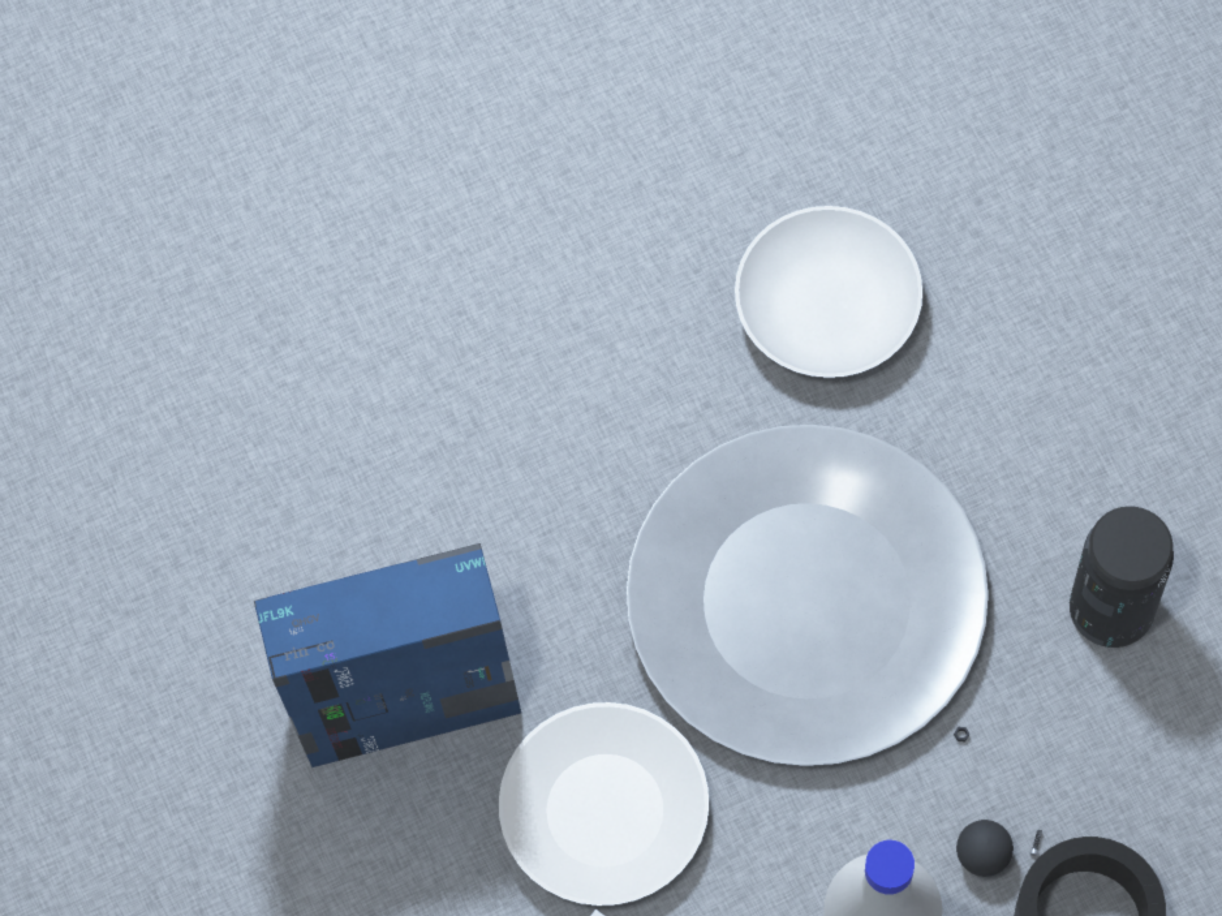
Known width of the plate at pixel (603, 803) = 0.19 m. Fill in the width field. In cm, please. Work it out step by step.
Actual size: about 19.0 cm (given)
There's nothing to calculate: the width is 19.0 cm.
